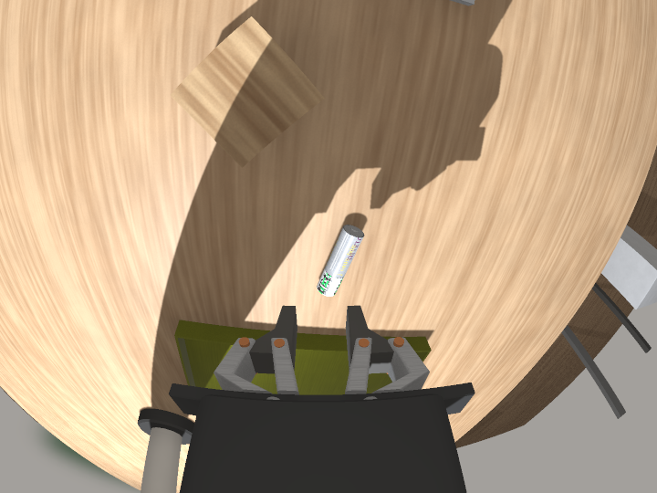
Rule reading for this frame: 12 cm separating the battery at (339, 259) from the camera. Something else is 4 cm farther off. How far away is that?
16 cm.
